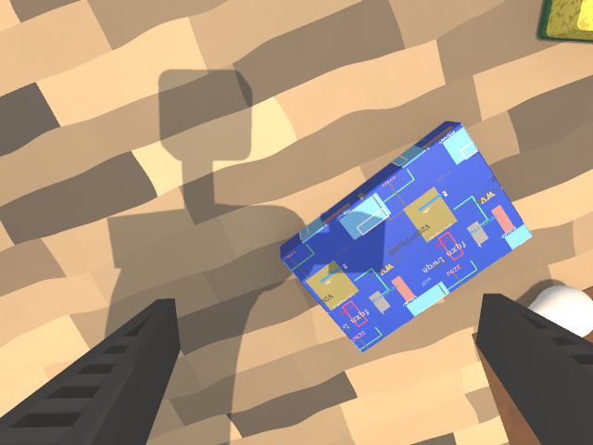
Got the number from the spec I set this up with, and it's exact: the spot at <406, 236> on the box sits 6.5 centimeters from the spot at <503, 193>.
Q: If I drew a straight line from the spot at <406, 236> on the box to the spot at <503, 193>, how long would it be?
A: 6.5 centimeters
